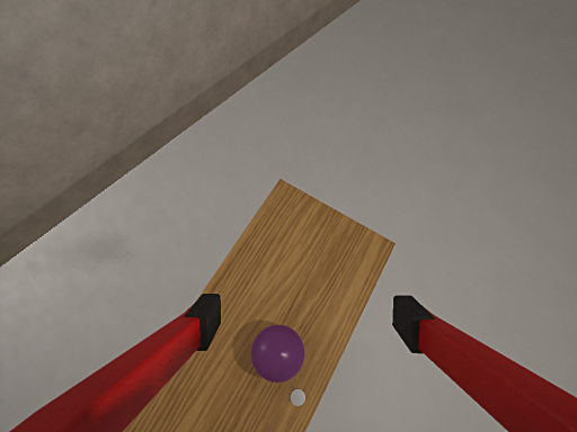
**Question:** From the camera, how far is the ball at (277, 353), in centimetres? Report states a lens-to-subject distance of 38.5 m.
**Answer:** That 38.5 m doesn't fit this picture. I'd estimate 38.5 cm.

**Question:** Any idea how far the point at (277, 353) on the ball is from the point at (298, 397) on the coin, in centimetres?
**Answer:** ~8.9 cm

